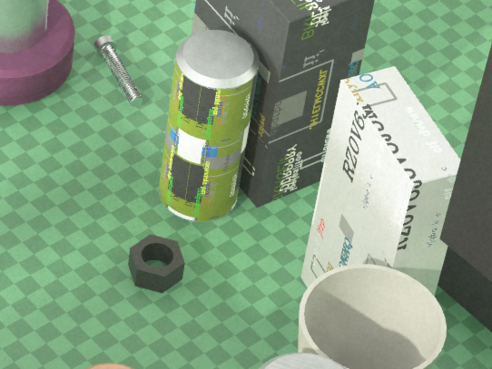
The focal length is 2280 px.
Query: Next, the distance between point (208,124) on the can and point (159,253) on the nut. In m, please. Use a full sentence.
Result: Measured point to point, point (208,124) on the can and point (159,253) on the nut are 0.1 m apart.
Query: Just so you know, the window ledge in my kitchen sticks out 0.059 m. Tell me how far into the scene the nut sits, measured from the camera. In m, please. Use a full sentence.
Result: Measured from the camera, the nut is 1.5 m away.
